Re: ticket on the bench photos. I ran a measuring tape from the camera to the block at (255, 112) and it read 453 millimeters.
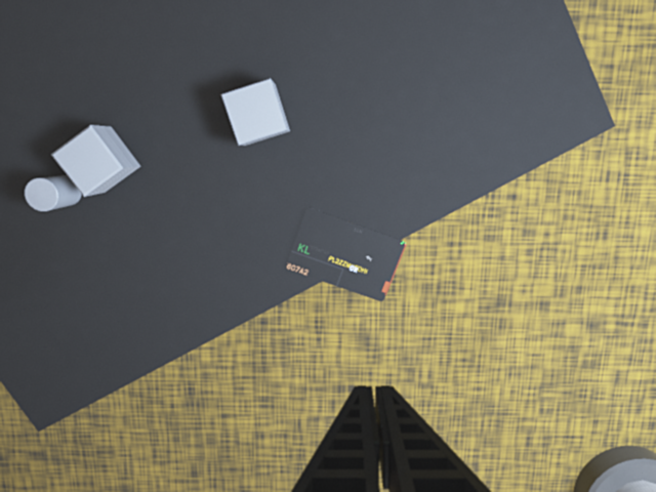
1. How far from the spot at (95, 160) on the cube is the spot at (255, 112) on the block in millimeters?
around 161mm
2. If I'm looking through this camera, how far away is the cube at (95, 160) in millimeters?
around 461mm
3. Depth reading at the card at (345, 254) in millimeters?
around 531mm
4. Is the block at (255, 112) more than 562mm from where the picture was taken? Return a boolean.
false
